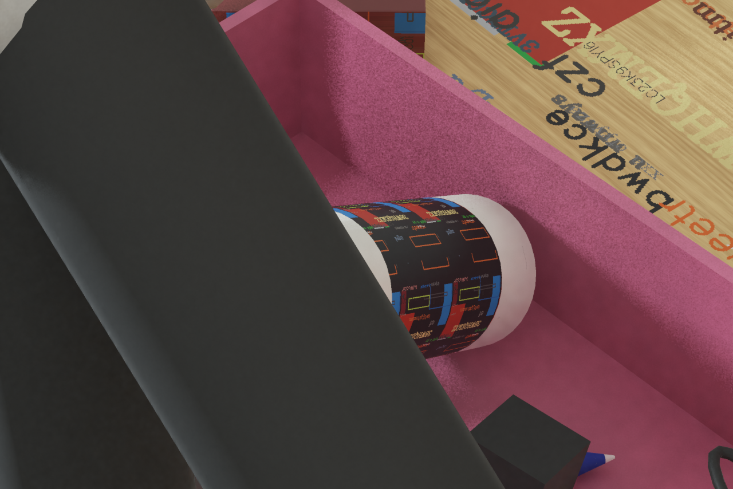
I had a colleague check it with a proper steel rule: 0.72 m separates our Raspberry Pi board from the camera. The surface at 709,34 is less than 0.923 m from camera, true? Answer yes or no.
no
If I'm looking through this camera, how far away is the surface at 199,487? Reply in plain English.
Around 1.124 m.
